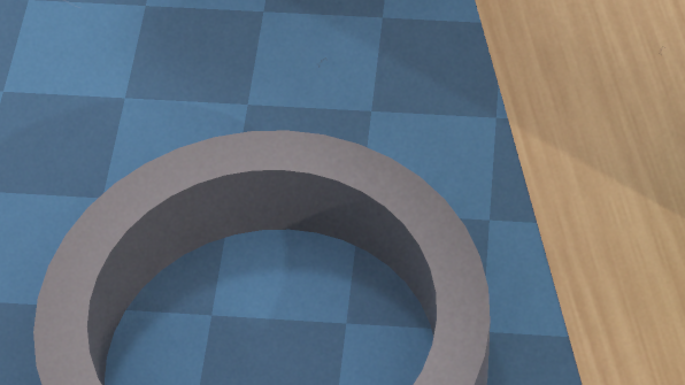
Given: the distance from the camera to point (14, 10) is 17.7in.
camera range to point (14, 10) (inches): 17.7
